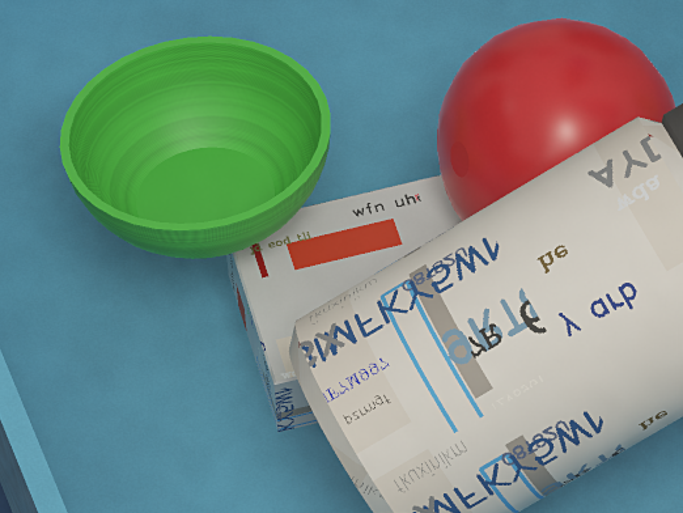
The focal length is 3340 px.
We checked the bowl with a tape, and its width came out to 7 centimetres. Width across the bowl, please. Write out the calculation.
True size = 7.0 cm, as given
So the width is 7.0 cm.
